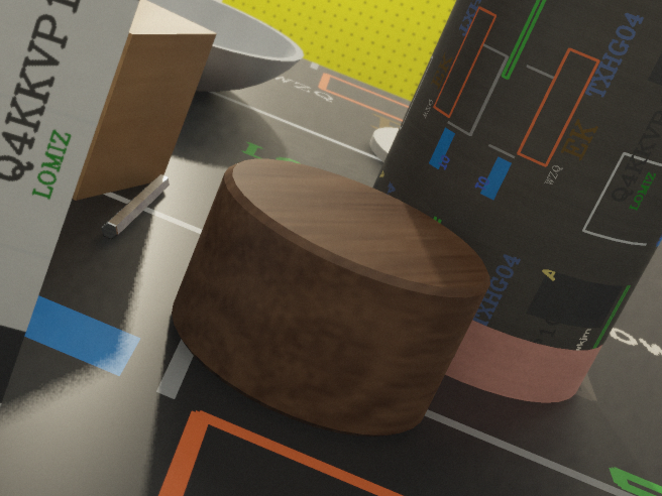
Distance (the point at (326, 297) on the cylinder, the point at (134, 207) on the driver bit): 0.09 metres.
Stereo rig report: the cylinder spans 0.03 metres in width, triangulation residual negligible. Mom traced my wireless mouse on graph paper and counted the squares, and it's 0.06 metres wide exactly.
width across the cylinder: 0.03 metres.
